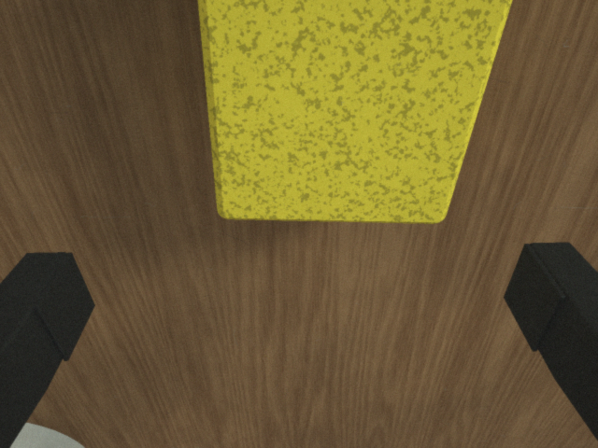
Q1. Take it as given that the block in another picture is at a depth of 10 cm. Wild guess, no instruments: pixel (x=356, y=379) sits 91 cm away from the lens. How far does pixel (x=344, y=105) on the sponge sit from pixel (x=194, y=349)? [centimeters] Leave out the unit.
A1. 16

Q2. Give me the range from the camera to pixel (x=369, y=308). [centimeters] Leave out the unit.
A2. 19

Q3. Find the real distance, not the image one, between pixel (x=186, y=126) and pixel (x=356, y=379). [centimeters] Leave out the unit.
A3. 16

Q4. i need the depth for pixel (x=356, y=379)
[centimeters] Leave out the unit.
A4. 23

